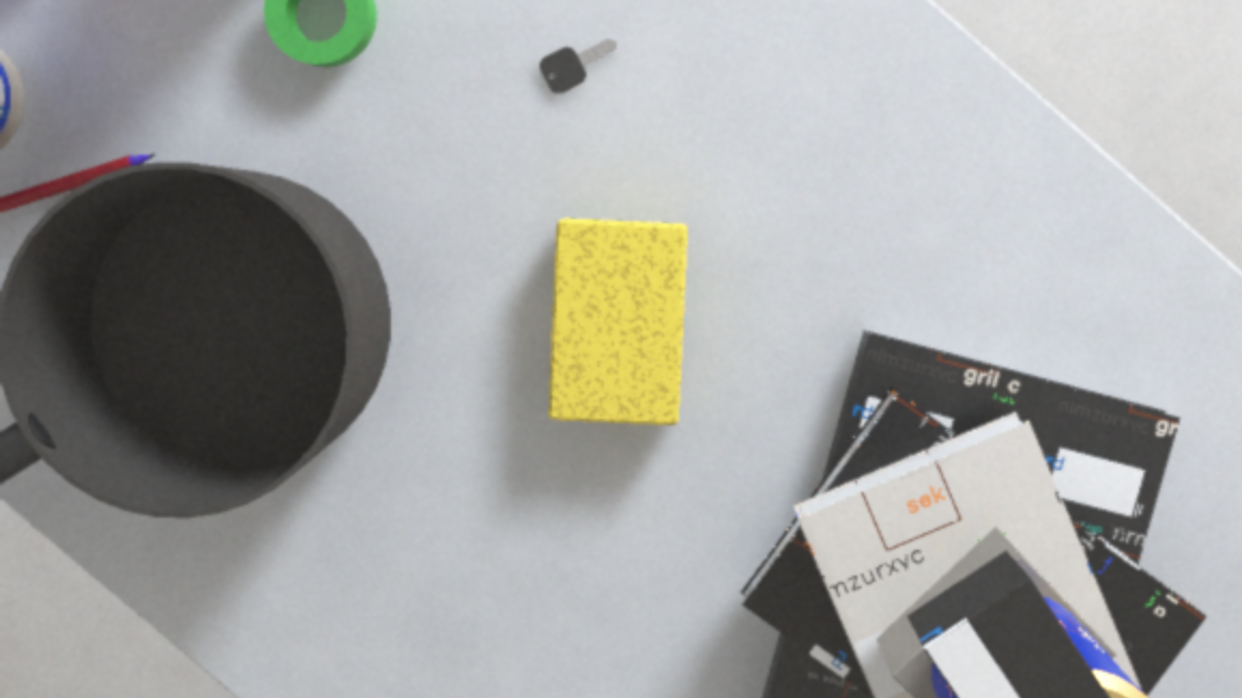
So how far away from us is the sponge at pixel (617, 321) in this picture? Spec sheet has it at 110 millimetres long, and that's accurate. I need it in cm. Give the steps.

Physical span ≈ 11.0 cm (given)
Edges: (613, 422), (622, 223)
Apparent span = √((622 - 613)² + (422 - 223)²) = 199 px
Focal length ≈ 1360 px
Distance from the camera = focal length · physical span / apparent span = 1360 · 11.0 / 199 = 75.2 cm
